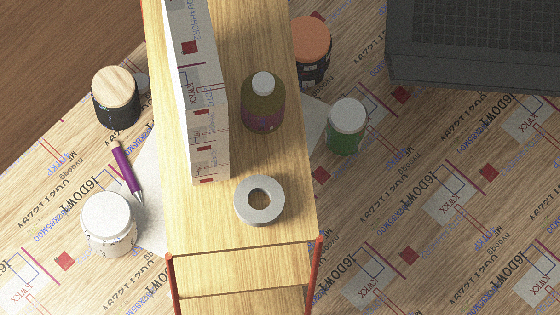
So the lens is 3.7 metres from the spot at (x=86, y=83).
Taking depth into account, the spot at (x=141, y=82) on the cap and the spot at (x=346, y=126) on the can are 0.38 metres apart.
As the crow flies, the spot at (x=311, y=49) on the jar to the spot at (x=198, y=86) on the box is 0.78 metres.
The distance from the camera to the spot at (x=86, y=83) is 3.7 metres.
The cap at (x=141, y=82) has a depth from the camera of 2.82 metres.
